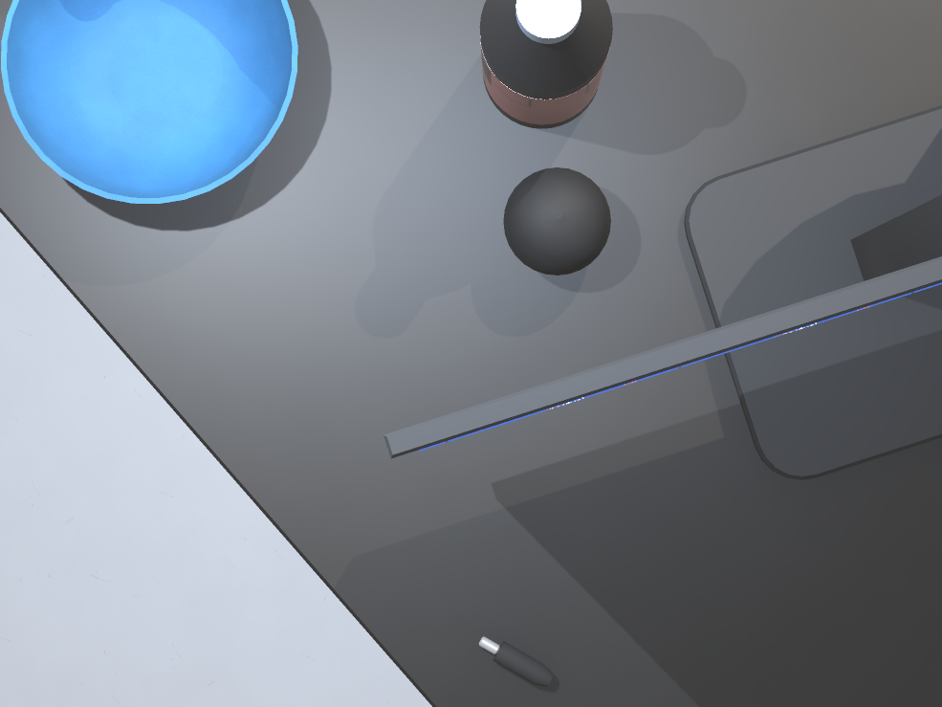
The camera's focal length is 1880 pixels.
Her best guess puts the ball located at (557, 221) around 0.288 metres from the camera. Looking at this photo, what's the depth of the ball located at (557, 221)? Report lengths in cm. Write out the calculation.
Physical span ≈ 5.5 cm
Edges: (519, 259), (594, 184)
Apparent span = √((594 - 519)² + (259 - 184)²) = 106 px
Depth = focal length · physical span / apparent span = 1880 · 5.5 / 106 = 97.5 cm
